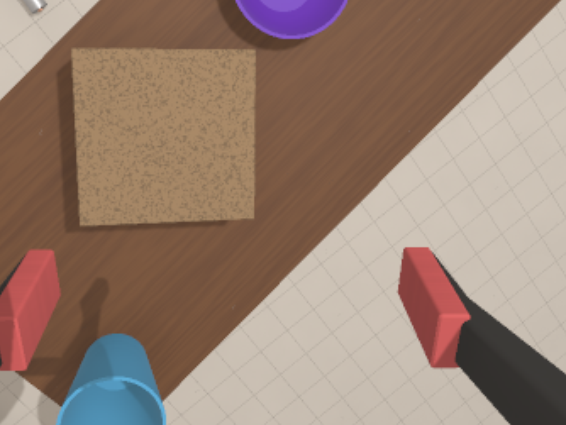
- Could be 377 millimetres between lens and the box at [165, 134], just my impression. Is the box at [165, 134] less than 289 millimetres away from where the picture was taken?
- No
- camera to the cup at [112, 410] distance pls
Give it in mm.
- ~507 millimetres
